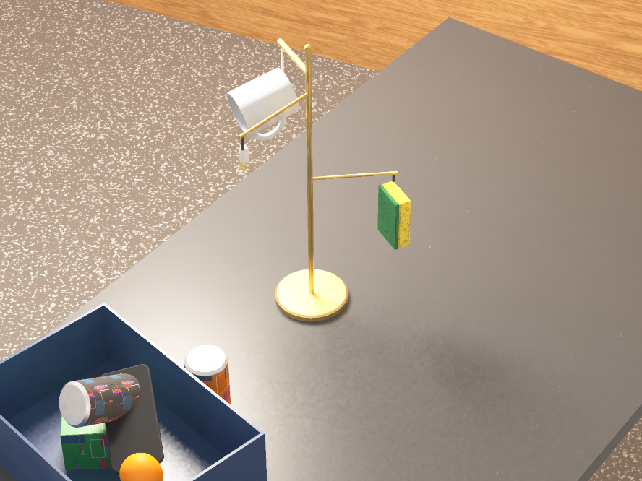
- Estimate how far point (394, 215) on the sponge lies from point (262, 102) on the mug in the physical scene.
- Around 0.9 ft, point to point.
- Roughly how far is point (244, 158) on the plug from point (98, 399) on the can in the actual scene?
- About 1.3 ft, straight-line.
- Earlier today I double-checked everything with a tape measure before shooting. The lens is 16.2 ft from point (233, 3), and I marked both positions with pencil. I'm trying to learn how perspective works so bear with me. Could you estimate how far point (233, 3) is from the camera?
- The stated value is 16.2 ft.
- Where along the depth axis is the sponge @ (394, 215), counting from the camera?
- Depth: 8.7 ft.
